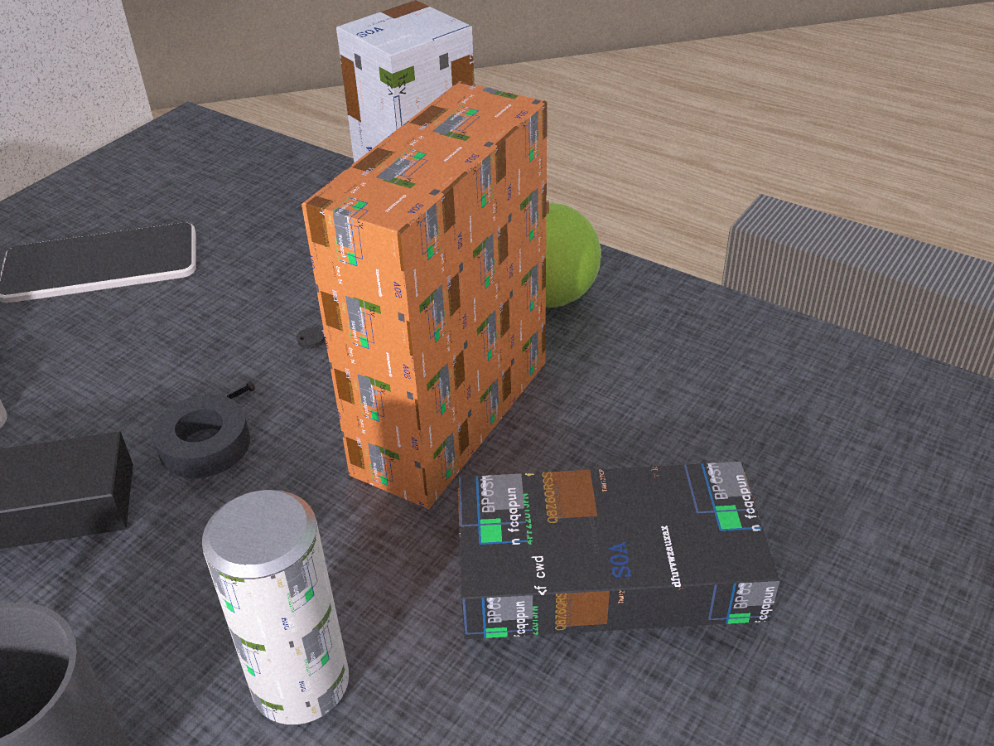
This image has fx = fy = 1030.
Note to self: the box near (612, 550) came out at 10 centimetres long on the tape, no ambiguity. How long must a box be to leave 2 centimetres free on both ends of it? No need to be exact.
14 centimetres
